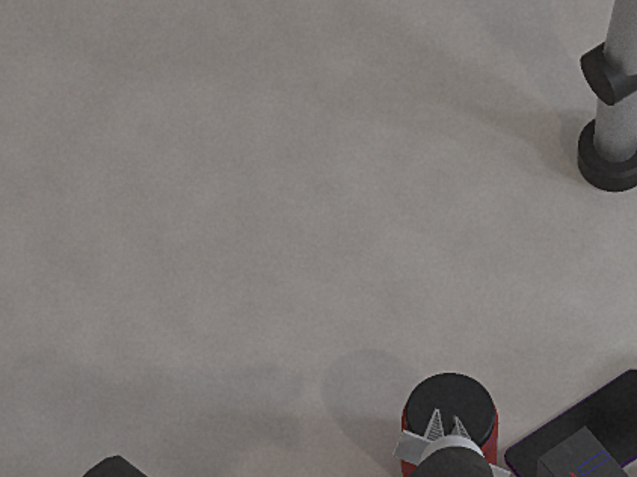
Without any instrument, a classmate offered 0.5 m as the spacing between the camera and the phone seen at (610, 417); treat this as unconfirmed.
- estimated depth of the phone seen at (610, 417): 4.2 m
